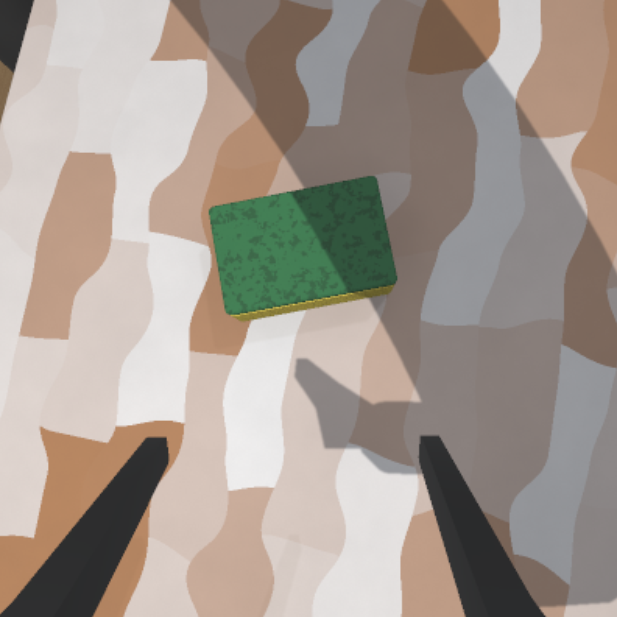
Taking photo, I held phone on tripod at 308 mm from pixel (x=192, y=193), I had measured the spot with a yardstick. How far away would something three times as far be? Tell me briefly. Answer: That would be 924 mm.
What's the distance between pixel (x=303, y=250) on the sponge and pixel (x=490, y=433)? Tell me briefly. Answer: 149 mm
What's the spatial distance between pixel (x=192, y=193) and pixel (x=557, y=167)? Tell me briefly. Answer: Straight line: 222 mm.
